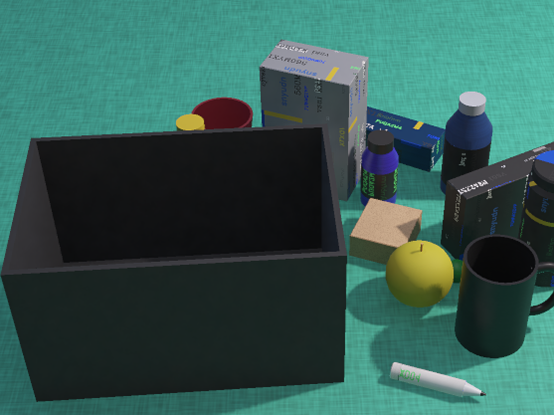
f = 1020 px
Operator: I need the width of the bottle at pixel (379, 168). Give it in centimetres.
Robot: approximately 4.1 centimetres
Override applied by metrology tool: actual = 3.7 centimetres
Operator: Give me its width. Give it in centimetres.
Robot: 3.7 centimetres
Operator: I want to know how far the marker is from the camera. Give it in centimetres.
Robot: approximately 89.4 centimetres
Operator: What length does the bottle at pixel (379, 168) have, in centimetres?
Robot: approximately 7.4 centimetres
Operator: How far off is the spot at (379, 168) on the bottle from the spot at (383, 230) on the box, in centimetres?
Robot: approximately 7 centimetres
